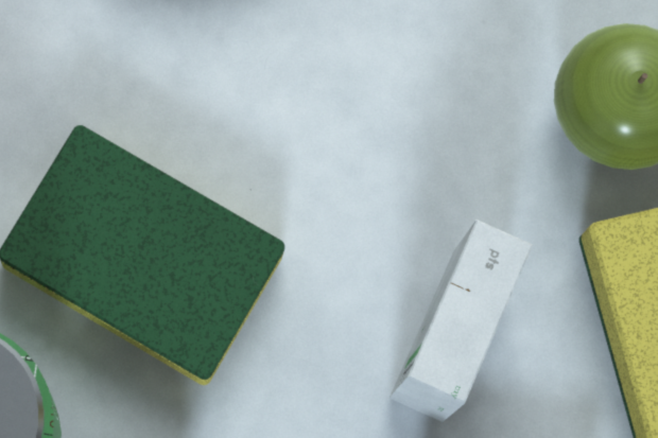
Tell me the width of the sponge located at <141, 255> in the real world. 73 mm
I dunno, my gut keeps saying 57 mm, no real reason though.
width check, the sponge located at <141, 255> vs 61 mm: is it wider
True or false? True
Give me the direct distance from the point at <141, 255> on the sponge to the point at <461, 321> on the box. 151 mm
